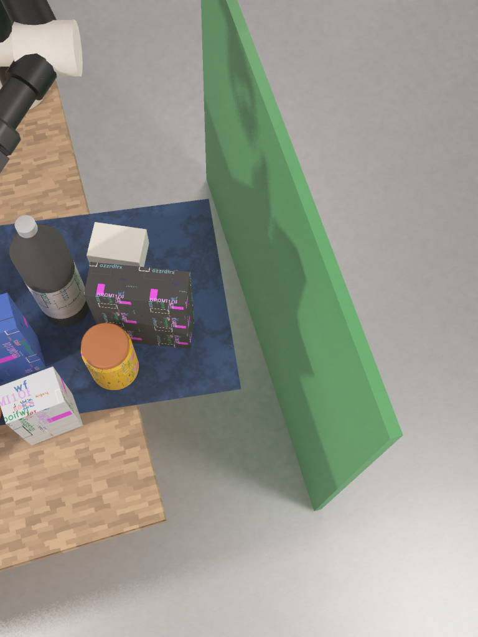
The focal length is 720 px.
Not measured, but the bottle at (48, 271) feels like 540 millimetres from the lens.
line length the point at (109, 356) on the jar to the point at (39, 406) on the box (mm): 140
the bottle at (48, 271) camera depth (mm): 1127
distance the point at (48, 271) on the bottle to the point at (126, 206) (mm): 1068
